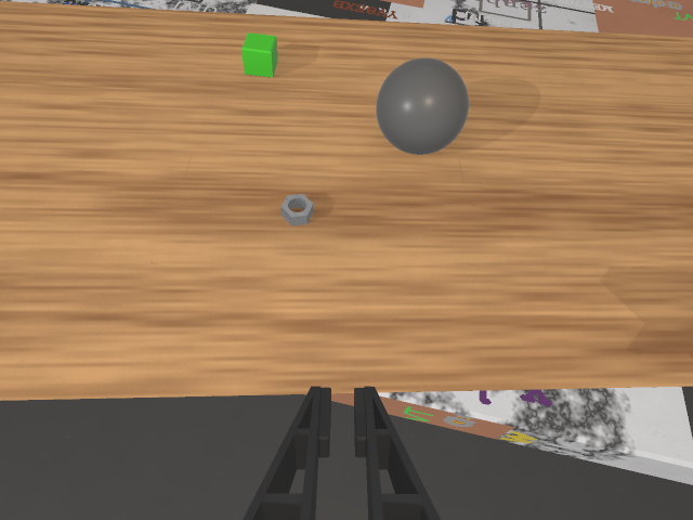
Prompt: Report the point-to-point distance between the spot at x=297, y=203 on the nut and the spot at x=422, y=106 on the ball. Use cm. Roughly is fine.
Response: 9

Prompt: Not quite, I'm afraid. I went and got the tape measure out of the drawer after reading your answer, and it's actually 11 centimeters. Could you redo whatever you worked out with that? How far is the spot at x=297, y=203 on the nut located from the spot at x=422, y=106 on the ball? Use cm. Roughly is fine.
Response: 11

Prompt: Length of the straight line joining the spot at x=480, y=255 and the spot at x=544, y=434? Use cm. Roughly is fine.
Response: 12

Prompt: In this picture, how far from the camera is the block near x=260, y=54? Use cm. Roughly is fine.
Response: 39

